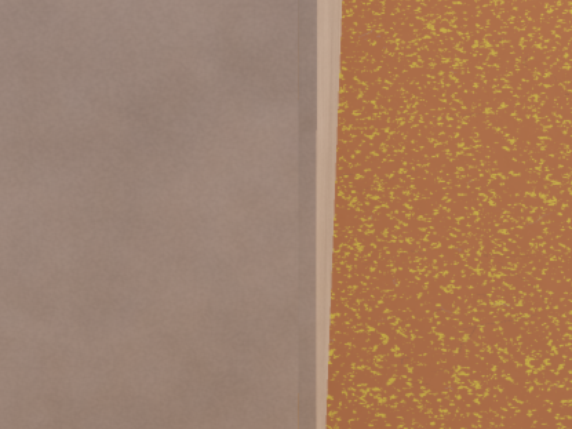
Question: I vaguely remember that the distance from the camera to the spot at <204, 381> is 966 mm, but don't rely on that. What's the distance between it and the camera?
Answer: Measured from the camera, the spot at <204, 381> is 937 mm away.

